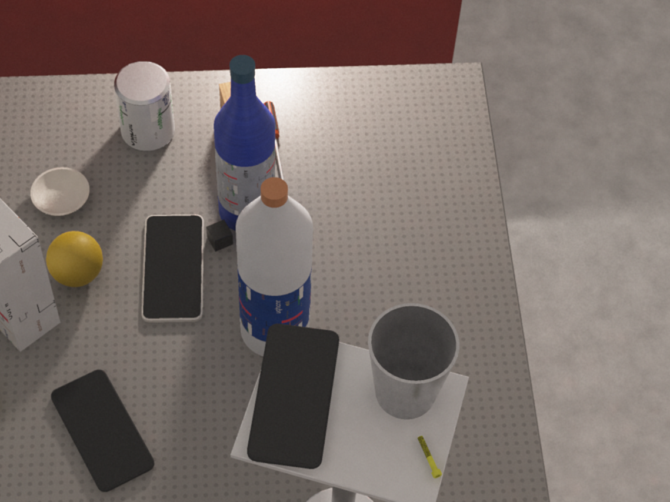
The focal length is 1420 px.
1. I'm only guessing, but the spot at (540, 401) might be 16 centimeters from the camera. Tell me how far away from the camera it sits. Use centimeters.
264
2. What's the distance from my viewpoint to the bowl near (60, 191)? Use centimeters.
190
